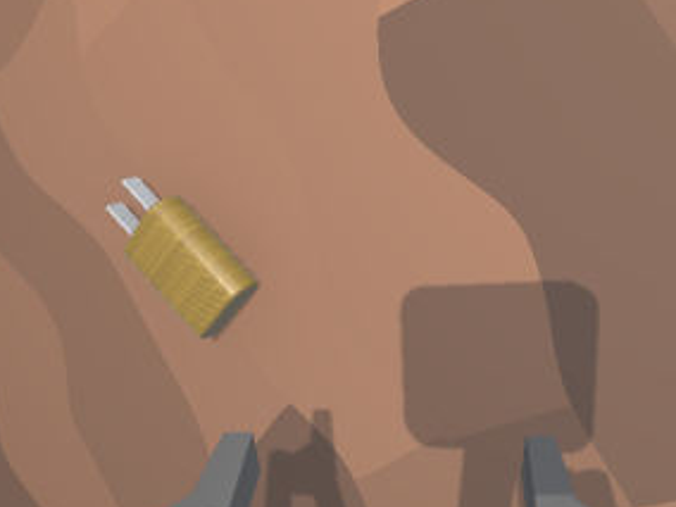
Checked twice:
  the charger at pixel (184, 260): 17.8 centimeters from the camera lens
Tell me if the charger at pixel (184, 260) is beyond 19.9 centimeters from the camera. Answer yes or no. no
